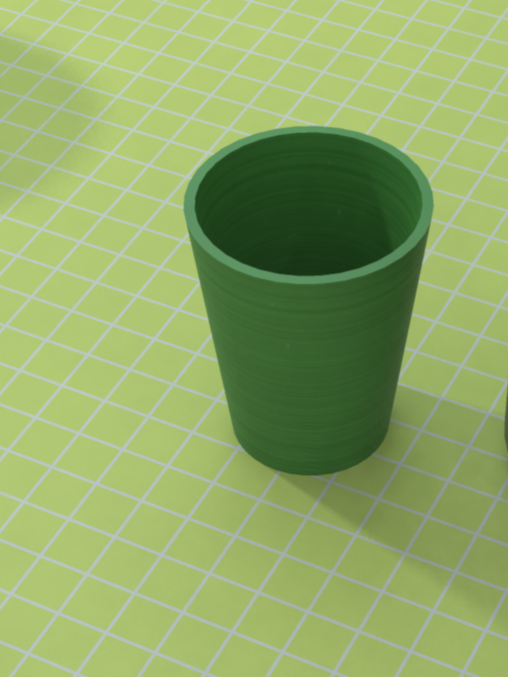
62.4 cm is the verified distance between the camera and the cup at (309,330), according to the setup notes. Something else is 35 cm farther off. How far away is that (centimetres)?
97.4

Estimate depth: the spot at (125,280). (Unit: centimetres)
76.7

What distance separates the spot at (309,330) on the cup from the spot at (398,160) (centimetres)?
7.2

